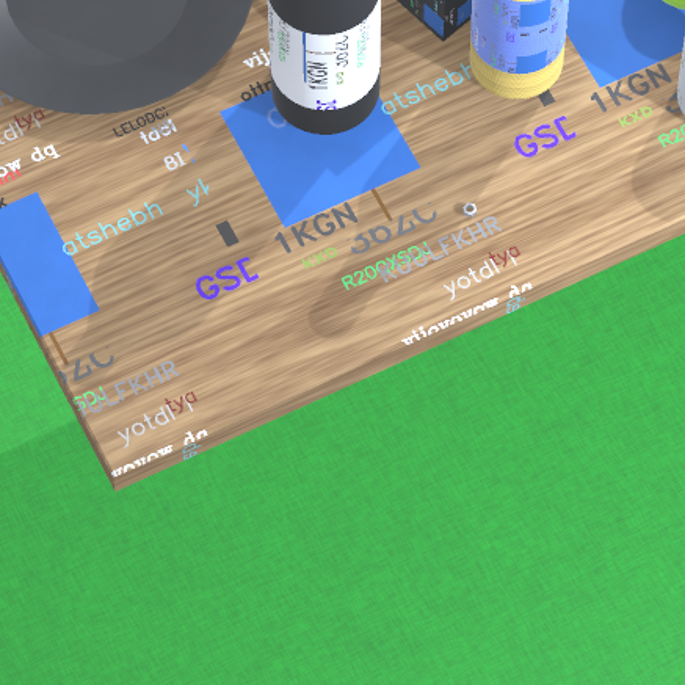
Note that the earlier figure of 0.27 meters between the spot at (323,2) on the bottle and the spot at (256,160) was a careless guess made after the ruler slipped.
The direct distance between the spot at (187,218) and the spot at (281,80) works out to 0.13 meters.
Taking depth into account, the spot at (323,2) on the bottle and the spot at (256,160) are 0.21 meters apart.
